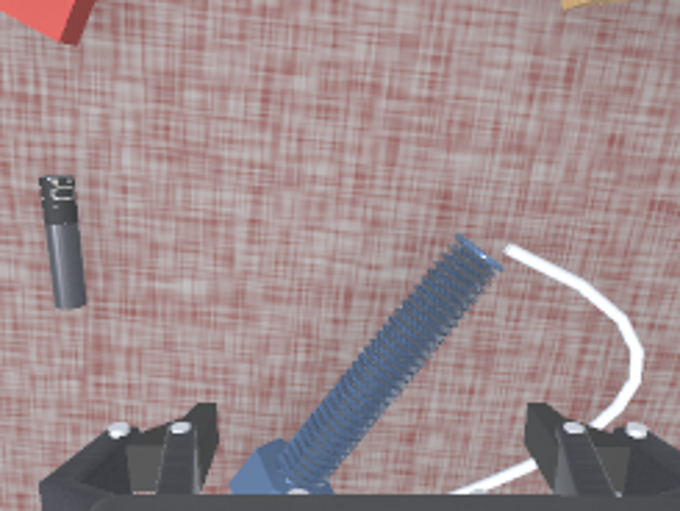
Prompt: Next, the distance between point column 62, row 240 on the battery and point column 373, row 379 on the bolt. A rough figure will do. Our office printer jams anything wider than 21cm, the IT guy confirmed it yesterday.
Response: 11cm

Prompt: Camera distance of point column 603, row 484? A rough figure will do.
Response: 12cm

